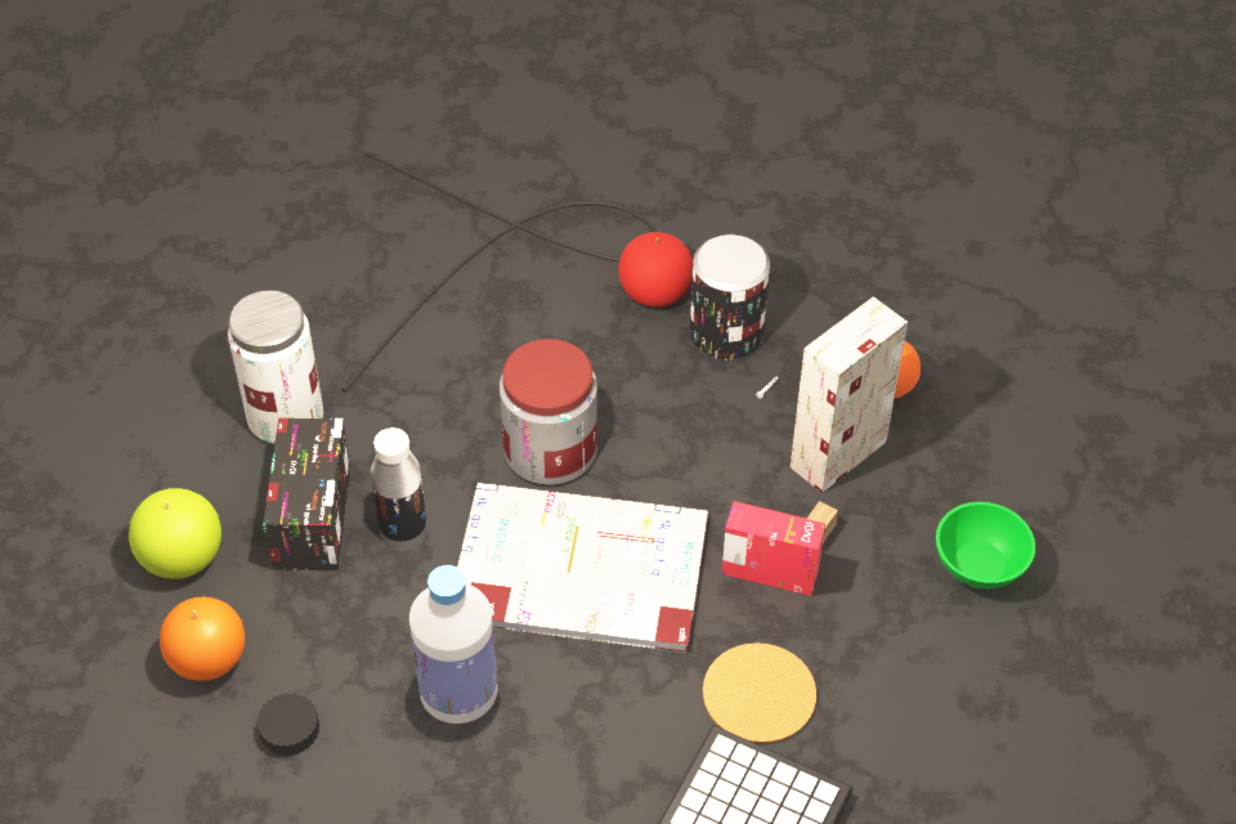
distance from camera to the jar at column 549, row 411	178 cm
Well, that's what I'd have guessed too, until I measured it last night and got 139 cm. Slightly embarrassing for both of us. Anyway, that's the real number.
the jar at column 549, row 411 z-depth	139 cm
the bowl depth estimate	142 cm
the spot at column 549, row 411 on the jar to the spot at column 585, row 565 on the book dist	11 cm
